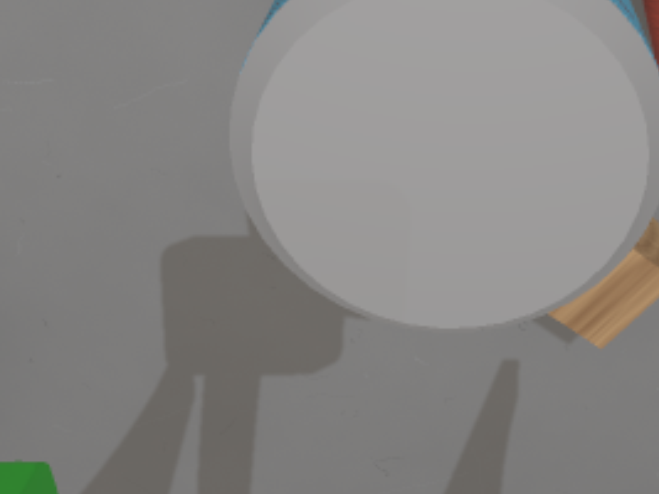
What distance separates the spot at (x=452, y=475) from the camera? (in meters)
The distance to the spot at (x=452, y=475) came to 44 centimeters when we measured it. 0.44
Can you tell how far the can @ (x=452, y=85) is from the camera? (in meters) 0.173
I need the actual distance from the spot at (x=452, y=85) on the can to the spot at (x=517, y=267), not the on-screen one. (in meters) 0.041
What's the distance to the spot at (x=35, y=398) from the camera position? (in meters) 0.439
